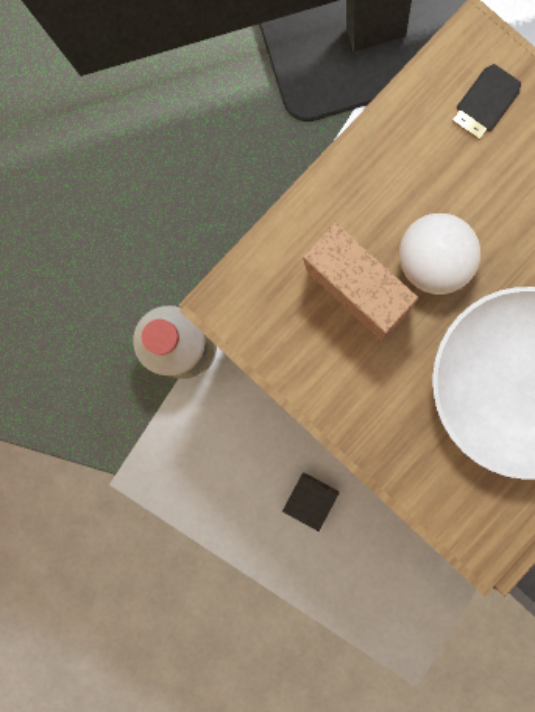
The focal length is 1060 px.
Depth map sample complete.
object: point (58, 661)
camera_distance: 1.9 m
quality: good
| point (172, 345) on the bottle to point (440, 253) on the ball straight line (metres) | 0.299 |
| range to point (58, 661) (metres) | 1.9 |
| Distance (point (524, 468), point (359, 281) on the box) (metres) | 0.163 |
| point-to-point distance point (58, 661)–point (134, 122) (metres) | 1.166 |
